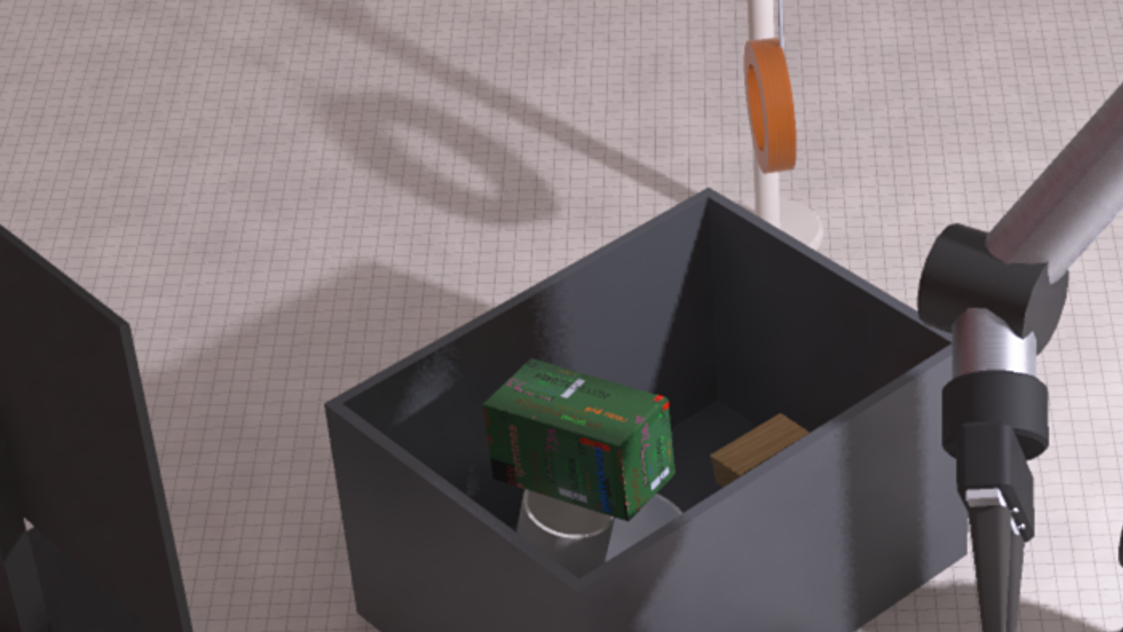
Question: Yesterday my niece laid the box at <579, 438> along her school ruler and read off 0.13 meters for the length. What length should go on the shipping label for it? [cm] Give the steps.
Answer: True size = 13.0 cm, as given
There's nothing to calculate: the length is 13.0 cm.
